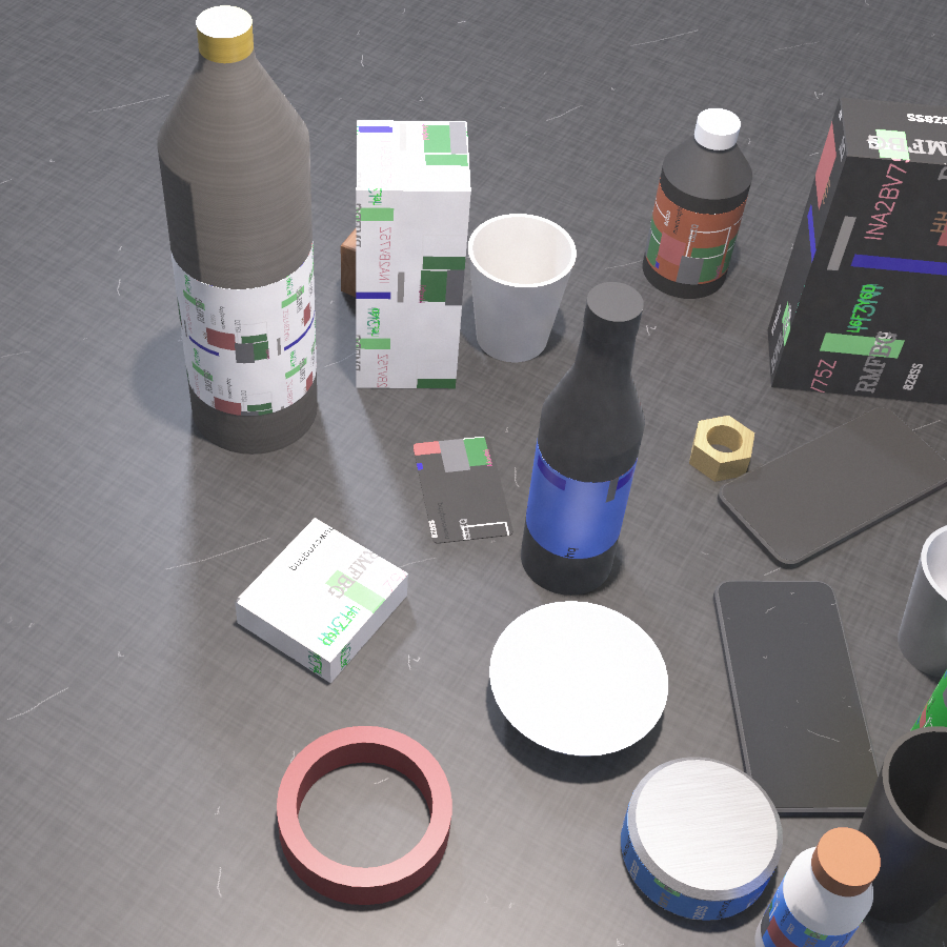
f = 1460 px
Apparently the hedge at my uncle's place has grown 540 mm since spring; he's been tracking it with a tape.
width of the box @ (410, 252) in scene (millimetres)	70
